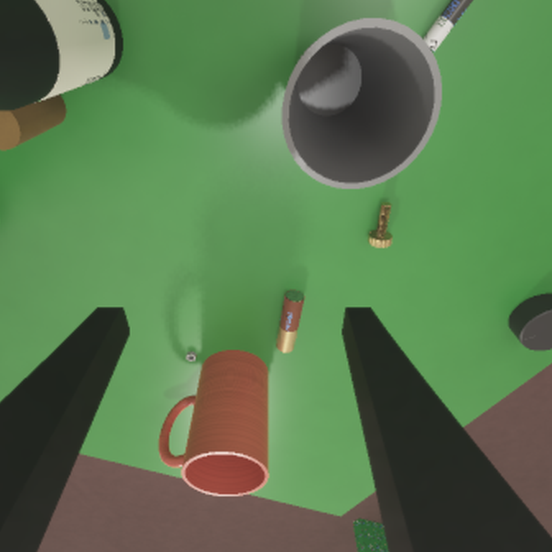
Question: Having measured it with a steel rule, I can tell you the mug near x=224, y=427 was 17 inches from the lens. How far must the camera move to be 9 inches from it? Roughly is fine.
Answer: 8 inches.

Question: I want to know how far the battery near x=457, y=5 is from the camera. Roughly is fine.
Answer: 12 inches.

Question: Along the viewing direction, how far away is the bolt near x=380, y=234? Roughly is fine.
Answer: 16 inches.

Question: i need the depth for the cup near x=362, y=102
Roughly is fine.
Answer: 13 inches.

